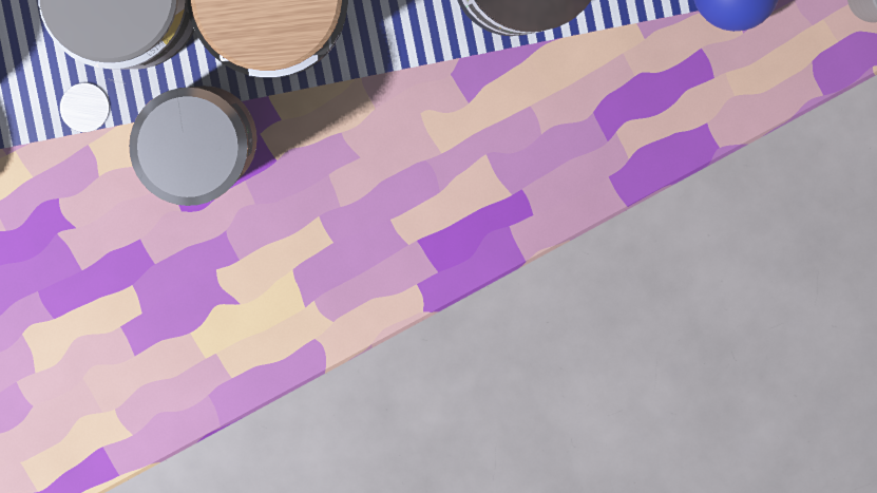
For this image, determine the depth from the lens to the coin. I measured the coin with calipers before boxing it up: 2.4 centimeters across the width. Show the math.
Physical size = 2.4 cm, as given
Opposite edges: (60, 107), (109, 107)
Size in pixels = 109 - 60 = 49 px
Focal length ~ 2360 px
Distance from the camera = focal length * physical size / size in pixels = 2360 * 2.4 / 49 = 115.6 cm
